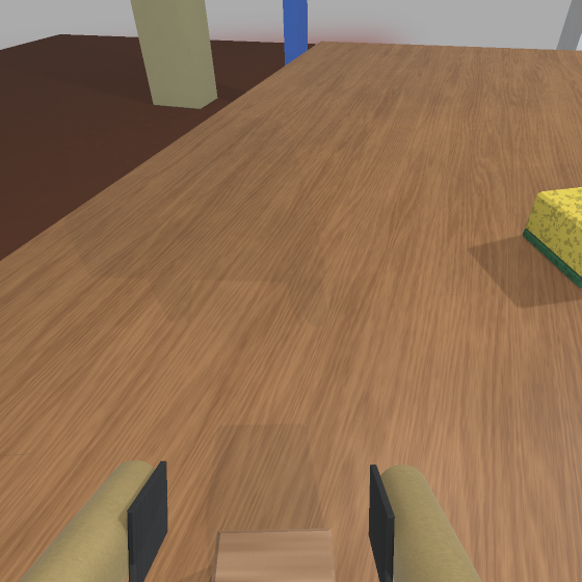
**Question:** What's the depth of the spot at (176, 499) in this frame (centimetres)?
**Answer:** 18 centimeters

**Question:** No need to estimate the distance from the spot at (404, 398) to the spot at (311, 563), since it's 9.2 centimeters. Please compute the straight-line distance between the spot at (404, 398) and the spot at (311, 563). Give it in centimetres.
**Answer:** 9.2 centimeters

